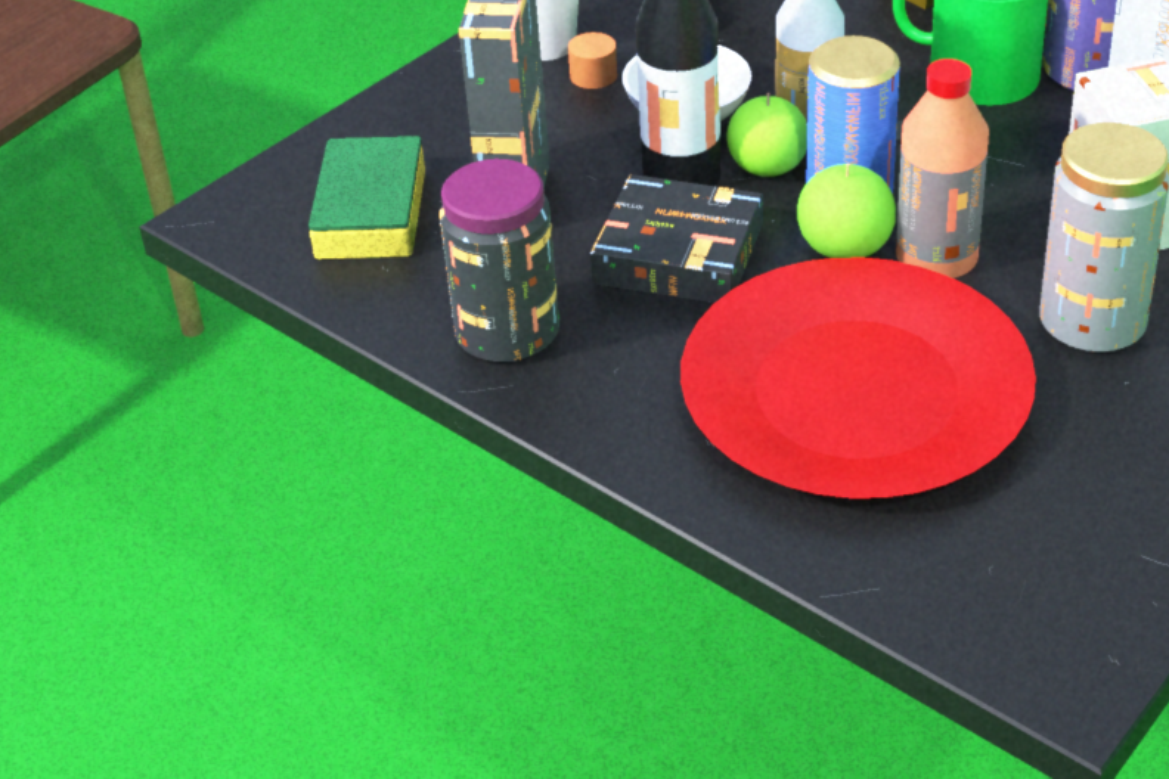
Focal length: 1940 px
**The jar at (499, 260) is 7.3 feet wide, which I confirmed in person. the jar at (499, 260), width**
That 7.3 feet doesn't fit this picture. I'd estimate 0.2 feet.

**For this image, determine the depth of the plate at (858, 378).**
Approx. 4.3 feet

